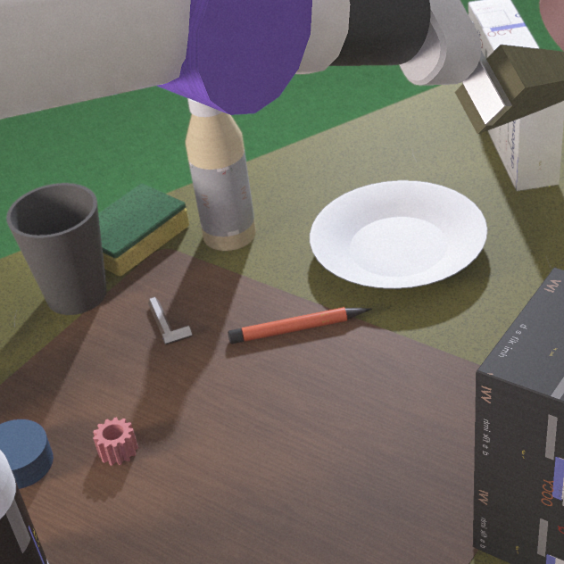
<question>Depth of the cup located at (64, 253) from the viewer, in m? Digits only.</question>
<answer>0.889</answer>
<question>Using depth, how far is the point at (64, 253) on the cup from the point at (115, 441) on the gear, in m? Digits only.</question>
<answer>0.172</answer>
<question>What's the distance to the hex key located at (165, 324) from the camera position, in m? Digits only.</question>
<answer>0.906</answer>
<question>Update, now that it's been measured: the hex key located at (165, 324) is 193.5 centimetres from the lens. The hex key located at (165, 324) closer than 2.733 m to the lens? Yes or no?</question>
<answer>Yes.</answer>
